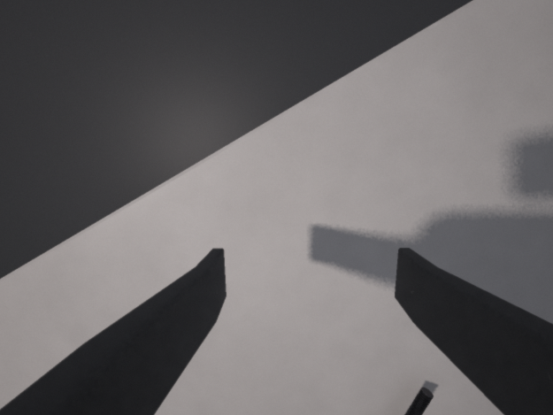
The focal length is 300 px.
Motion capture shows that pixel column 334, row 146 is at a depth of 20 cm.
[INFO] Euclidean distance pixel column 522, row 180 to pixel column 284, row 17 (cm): 104
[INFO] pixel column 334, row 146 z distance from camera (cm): 20
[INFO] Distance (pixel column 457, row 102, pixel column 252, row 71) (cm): 97
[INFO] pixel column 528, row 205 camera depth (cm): 20
